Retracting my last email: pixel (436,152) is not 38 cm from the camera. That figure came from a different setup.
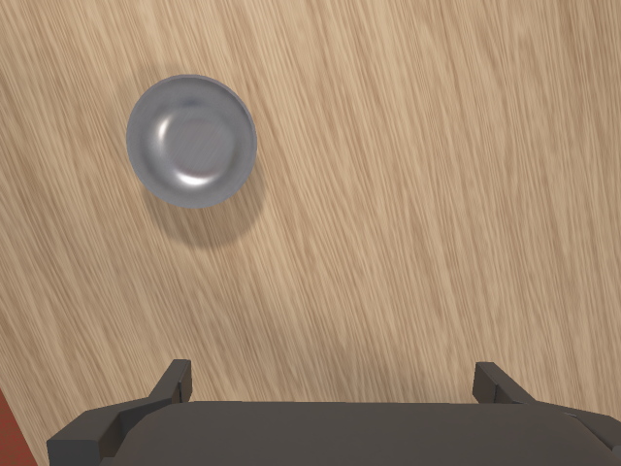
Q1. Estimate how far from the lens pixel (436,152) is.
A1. ~41 cm

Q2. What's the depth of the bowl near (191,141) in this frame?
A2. ~38 cm

